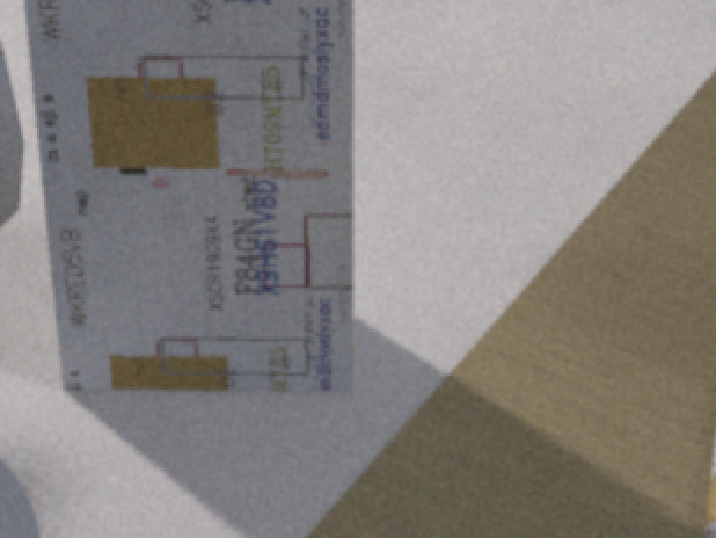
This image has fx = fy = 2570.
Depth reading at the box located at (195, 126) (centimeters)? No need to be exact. Approximately 71 centimetres
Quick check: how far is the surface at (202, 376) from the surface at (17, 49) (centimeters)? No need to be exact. Approximately 19 centimetres
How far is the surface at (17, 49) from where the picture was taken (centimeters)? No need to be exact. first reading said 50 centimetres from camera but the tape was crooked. Approximately 91 centimetres
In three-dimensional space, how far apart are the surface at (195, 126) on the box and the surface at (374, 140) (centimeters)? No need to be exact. Approximately 17 centimetres
